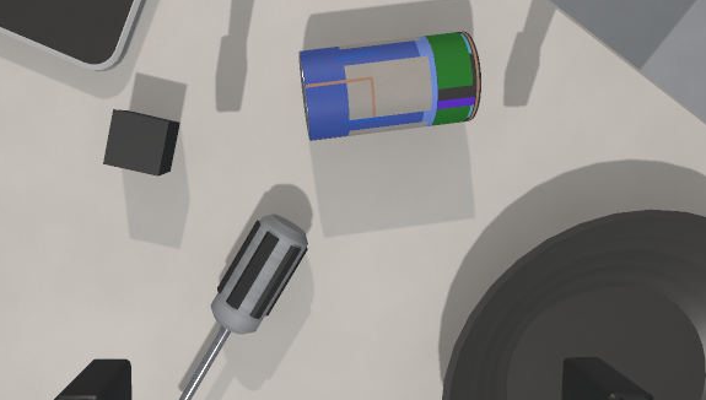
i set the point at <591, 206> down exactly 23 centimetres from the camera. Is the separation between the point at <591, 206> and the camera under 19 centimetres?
no
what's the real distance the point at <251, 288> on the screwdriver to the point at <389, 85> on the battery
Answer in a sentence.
From the point at <251, 288> on the screwdriver to the point at <389, 85> on the battery it is 9 centimetres.
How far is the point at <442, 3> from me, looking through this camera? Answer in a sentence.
In camera coordinates, the point at <442, 3> has a depth of 21.1 centimetres.
